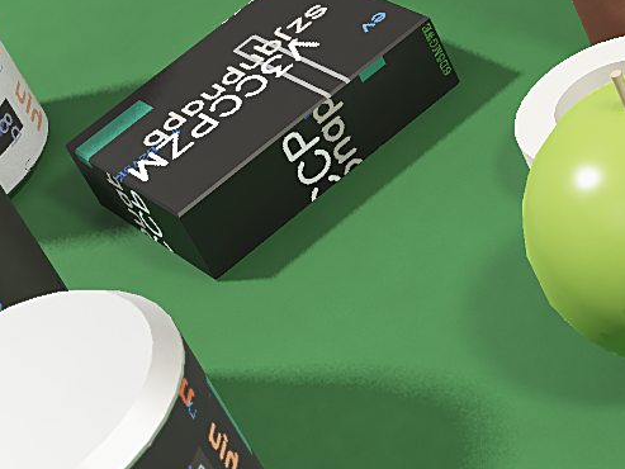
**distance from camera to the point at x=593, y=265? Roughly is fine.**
~0.48 m

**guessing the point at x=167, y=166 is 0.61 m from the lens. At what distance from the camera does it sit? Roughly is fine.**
~0.63 m

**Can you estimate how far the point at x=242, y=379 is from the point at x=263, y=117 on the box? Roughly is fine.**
~0.09 m

